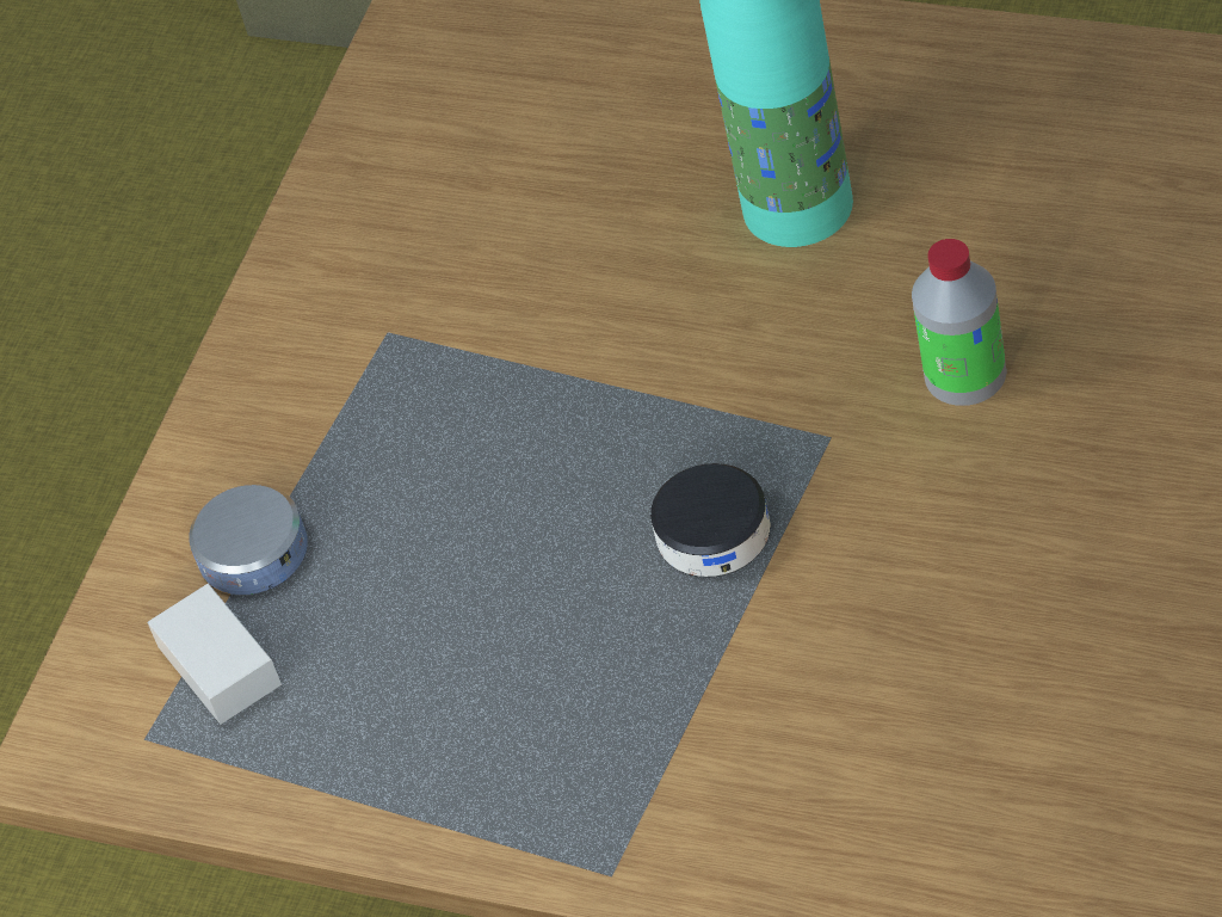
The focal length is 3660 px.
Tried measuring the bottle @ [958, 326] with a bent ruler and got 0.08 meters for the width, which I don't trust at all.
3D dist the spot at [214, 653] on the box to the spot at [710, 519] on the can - 0.37 meters.
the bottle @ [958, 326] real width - 0.06 meters.
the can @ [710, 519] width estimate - 0.08 meters.
